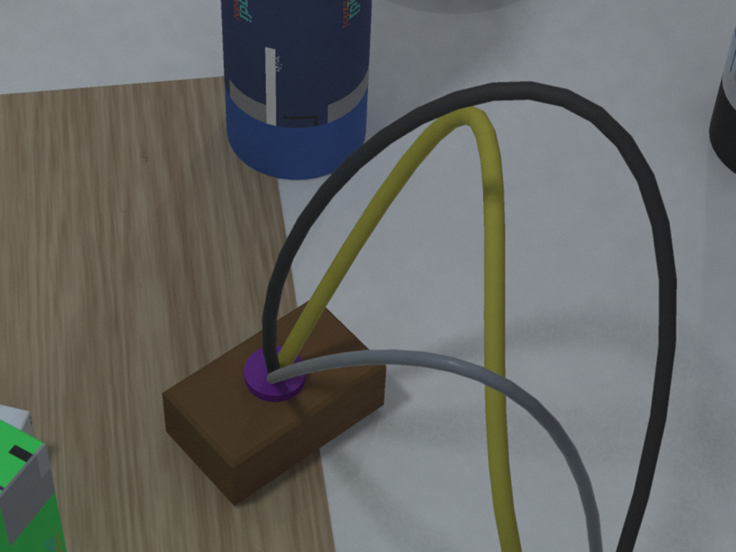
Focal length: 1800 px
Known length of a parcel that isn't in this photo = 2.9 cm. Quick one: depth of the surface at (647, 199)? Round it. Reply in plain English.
Measured from the camera, the surface at (647, 199) is 61 cm away.
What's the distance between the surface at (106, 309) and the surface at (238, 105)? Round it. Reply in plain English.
A string stretched from the surface at (106, 309) to the surface at (238, 105) would measure 13 cm.
